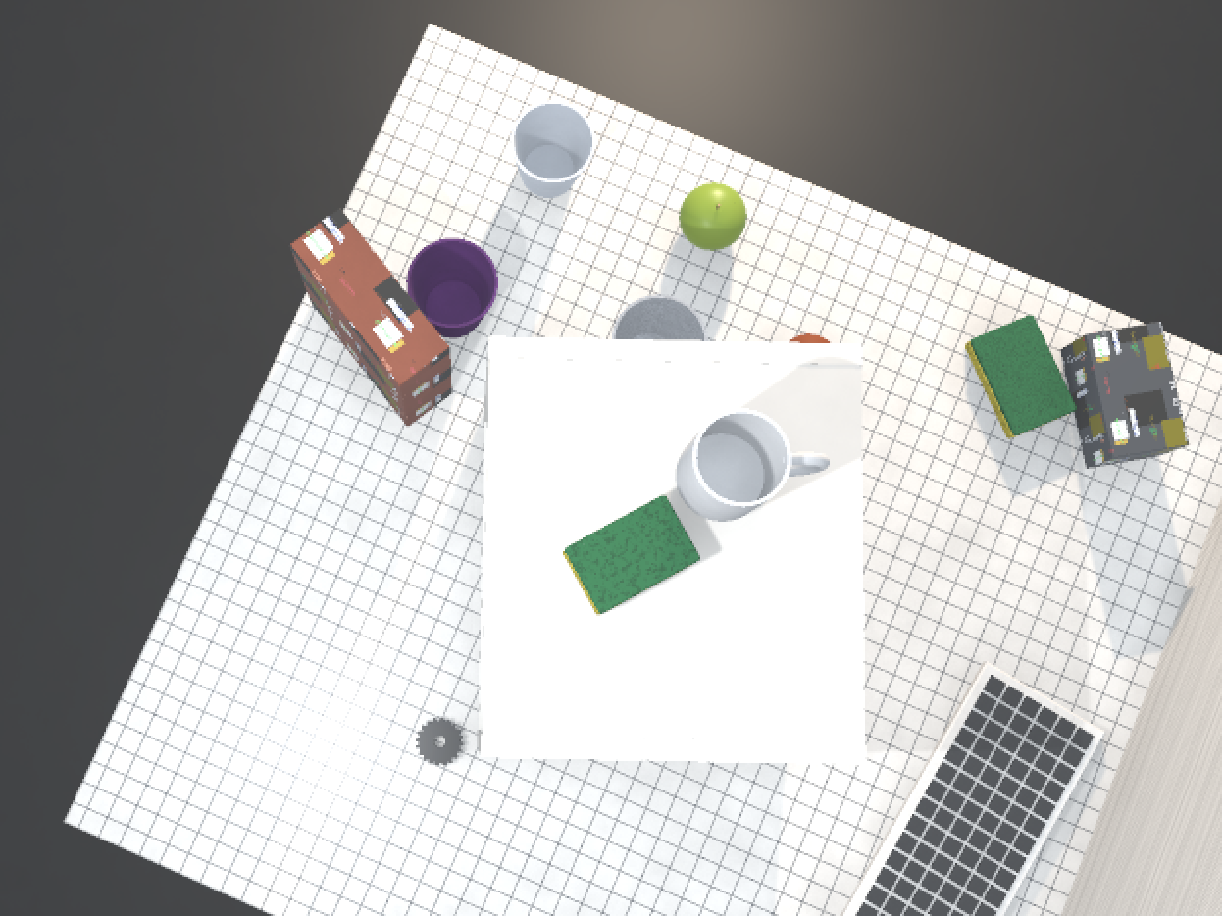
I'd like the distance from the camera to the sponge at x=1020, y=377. 1.63 meters
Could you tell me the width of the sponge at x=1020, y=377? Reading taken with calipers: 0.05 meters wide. 0.05 meters
